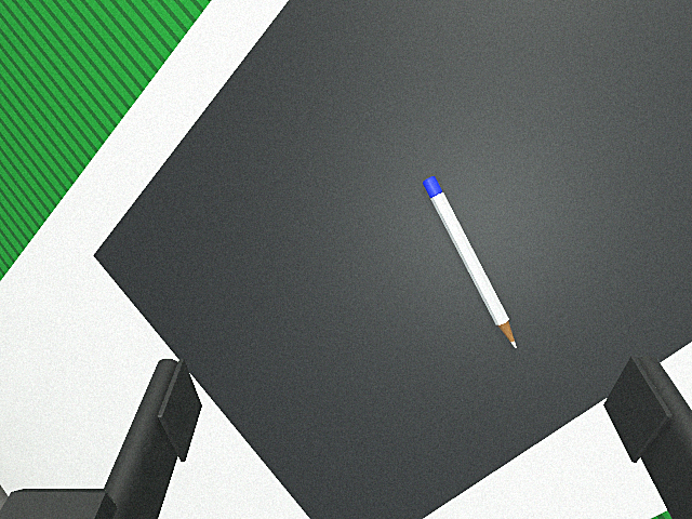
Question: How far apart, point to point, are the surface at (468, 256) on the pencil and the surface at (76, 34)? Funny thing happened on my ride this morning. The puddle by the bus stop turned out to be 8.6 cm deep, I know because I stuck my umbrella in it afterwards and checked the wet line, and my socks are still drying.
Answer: 178.9 cm

